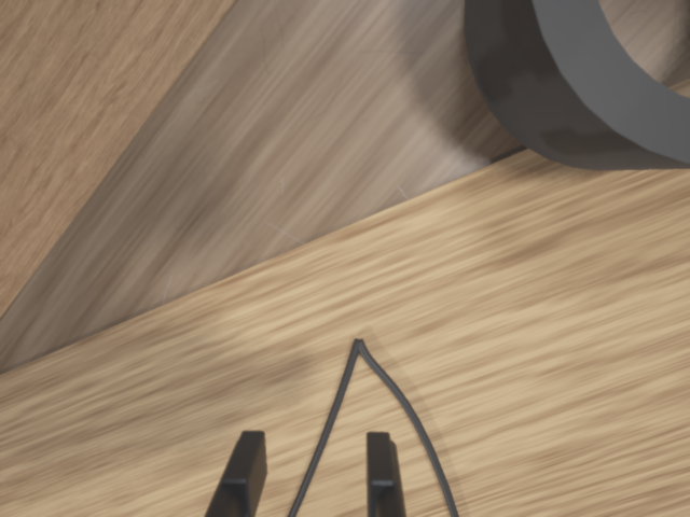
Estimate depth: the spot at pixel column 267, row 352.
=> 15.3 cm
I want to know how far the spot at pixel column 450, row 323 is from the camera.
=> 14.8 cm
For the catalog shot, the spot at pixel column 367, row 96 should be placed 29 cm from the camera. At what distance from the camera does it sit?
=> 13.4 cm
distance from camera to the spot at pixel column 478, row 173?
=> 13.6 cm
